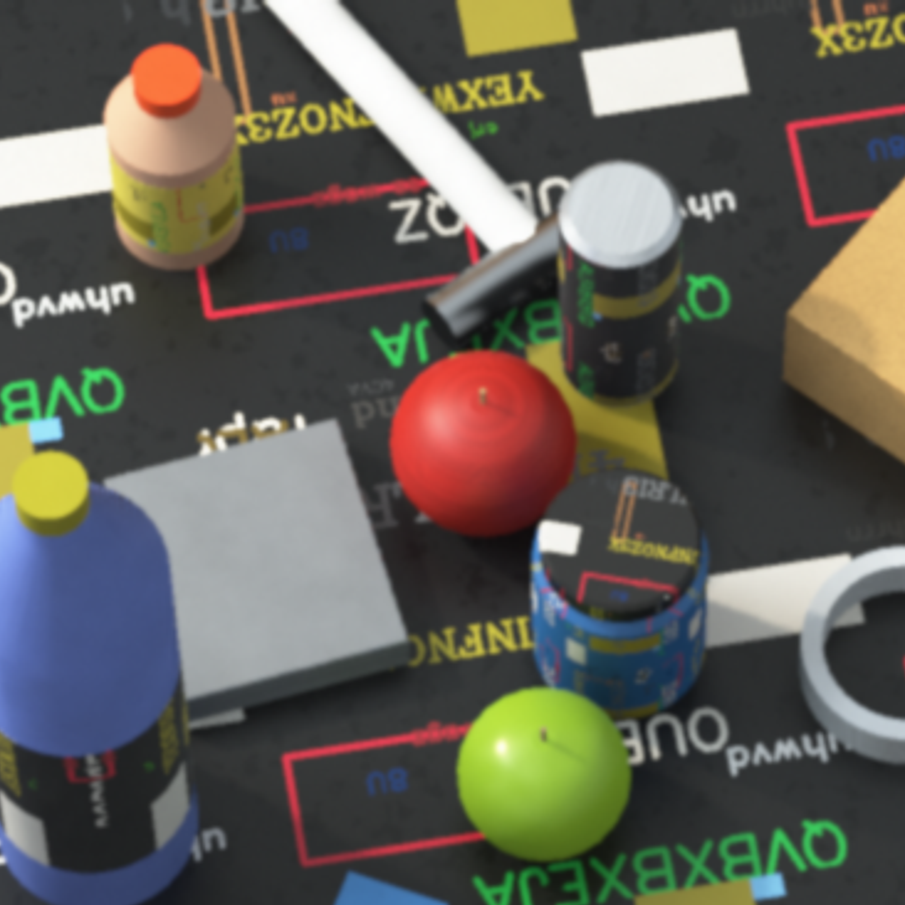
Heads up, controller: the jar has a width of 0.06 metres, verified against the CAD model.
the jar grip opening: 0.06 metres
